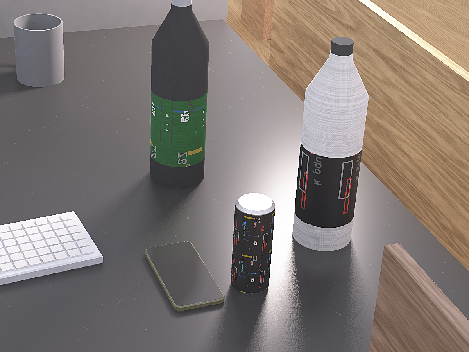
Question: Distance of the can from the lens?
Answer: ~1.33 m

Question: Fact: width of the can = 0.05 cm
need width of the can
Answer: It looks closer to 0.05 m, so I'd double-check that 0.05 cm.

